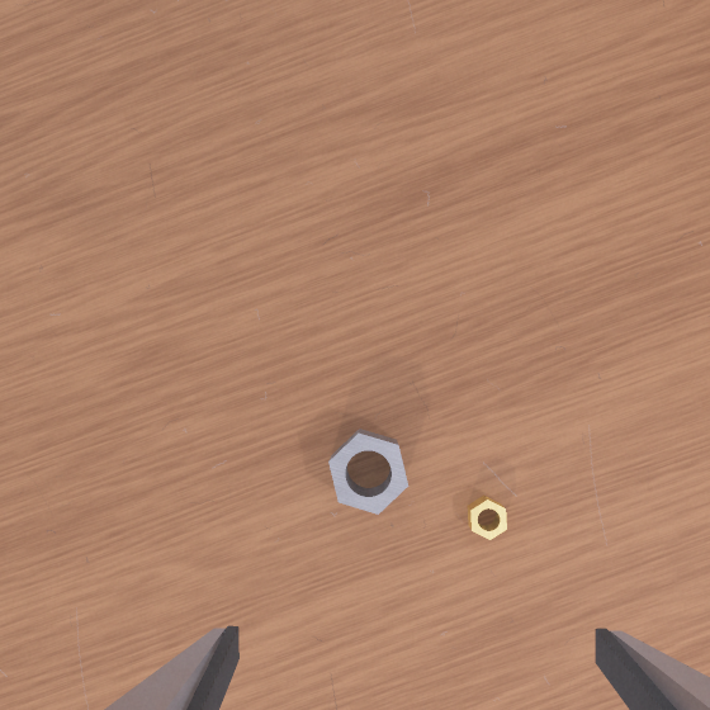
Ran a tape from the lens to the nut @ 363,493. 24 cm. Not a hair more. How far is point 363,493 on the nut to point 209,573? ~8.8 cm
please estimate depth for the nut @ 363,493 24 cm
